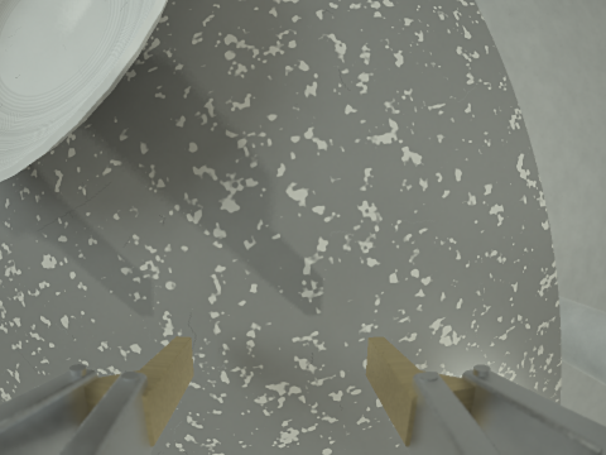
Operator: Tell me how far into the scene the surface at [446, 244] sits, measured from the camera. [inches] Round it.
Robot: ~5 inches
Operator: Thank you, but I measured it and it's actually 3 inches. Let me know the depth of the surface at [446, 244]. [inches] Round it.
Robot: 3 inches
